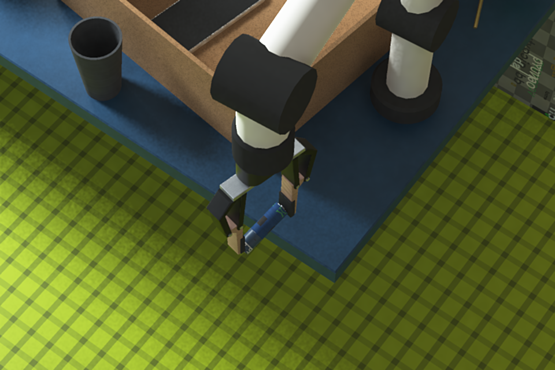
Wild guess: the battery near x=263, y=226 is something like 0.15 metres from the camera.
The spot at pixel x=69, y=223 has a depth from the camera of 2.51 metres.
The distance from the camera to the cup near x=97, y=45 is 1.89 metres.
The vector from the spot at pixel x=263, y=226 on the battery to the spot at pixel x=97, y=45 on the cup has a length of 0.43 metres.
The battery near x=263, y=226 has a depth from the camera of 1.61 metres.
